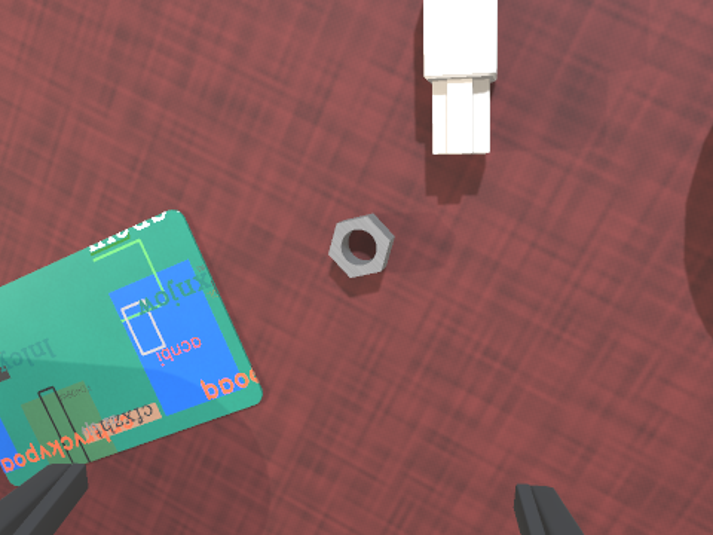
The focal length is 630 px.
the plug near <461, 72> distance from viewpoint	5 inches
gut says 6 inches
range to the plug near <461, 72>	5 inches
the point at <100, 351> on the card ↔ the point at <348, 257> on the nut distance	3 inches
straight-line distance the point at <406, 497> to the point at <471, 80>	4 inches
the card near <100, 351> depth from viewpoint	7 inches
